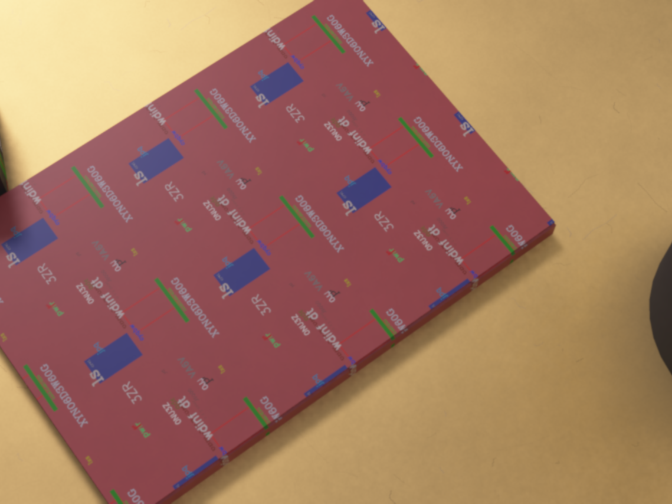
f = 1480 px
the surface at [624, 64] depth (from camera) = 593 millimetres
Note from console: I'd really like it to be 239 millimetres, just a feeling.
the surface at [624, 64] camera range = 593 millimetres
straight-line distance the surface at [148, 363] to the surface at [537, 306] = 146 millimetres
